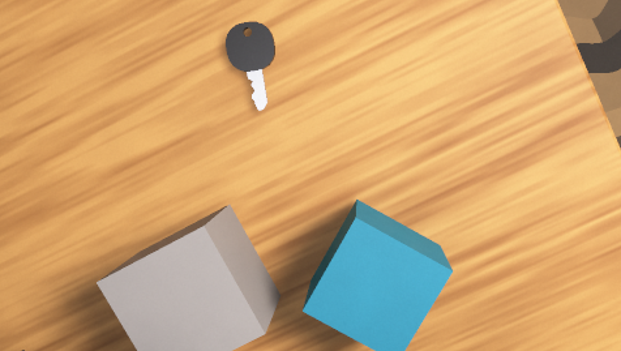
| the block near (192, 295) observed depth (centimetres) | 26.7 |
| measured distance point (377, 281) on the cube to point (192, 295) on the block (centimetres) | 7.6 |
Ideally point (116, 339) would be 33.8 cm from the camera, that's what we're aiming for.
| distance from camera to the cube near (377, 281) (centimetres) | 26.6 |
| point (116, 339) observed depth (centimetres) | 32.8 |
